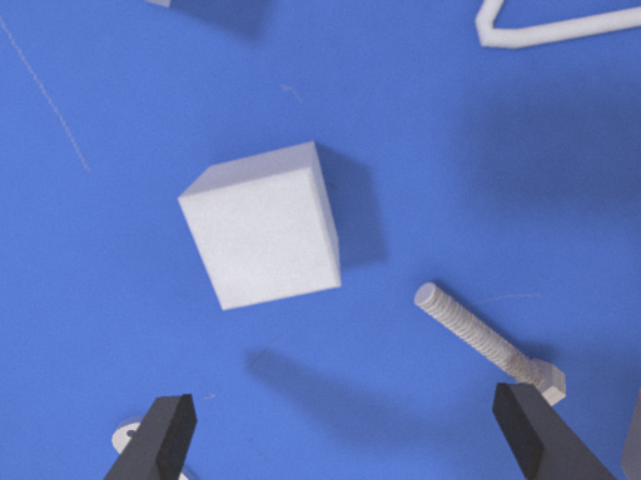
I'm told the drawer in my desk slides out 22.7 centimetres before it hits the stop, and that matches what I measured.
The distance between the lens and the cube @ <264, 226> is 8.6 centimetres.
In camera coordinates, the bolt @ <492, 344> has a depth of 12.1 centimetres.
